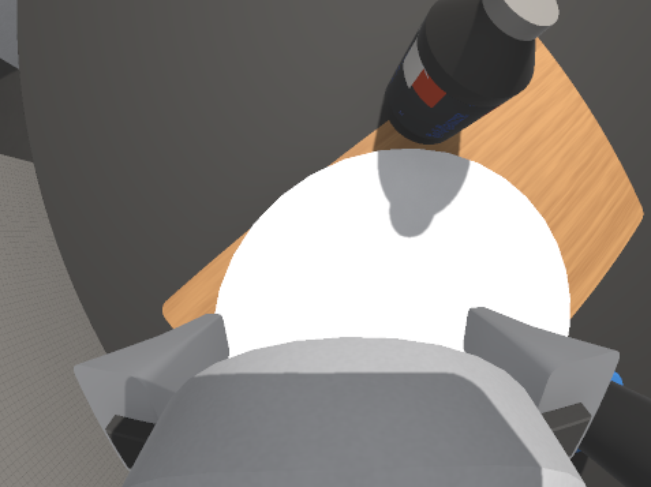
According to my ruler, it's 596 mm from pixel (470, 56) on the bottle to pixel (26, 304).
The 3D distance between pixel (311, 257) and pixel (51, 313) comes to 501 mm.
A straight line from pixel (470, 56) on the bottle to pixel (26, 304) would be 596 mm long.
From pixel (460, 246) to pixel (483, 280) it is 29 mm.
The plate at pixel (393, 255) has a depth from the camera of 205 mm.
